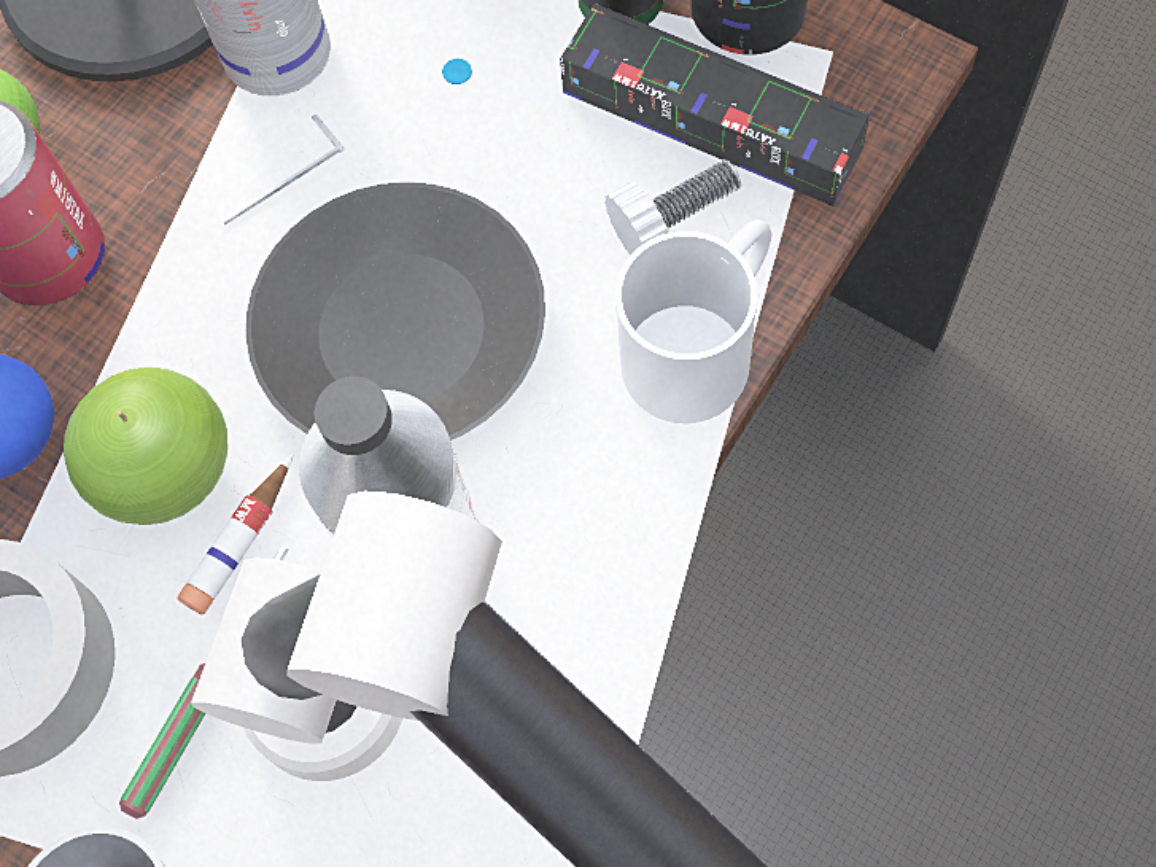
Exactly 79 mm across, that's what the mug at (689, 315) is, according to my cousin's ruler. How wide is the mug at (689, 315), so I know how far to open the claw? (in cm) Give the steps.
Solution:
Physical size ≈ 7.9 cm, as given
Answer: 7.9 cm
